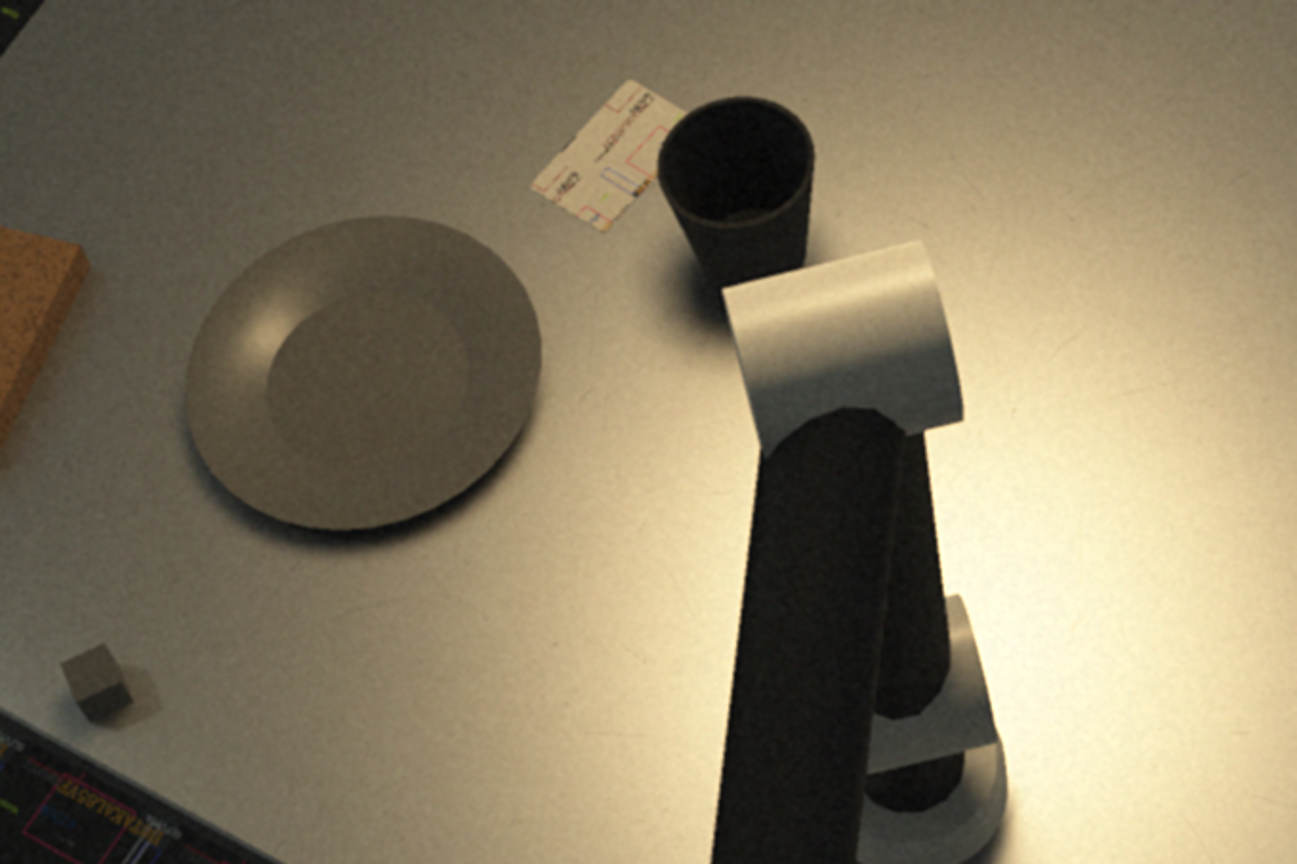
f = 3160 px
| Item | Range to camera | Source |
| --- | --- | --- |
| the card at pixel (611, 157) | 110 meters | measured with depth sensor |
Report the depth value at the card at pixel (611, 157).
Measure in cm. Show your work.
110 meters can't be right, so I'll go by the picture.
Actual size ≈ 8.3 cm
Edge pixels: (567, 209), (665, 102)
Apparent size = sqrt((665 - 567)^2 + (209 - 102)^2) = 145 px
Depth = focal length * actual size / apparent size = 3160 * 8.3 / 145 = 180.9 cm
